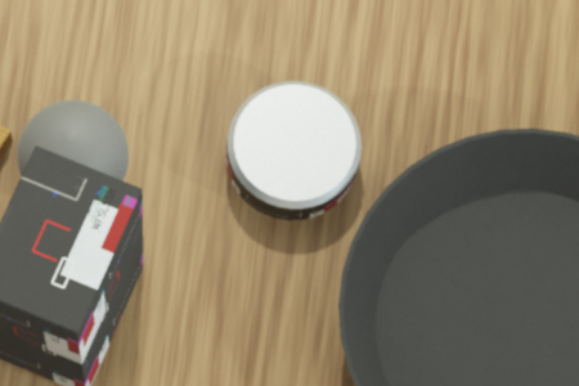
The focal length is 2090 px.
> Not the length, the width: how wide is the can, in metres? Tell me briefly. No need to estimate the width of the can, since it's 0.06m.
0.06m wide.
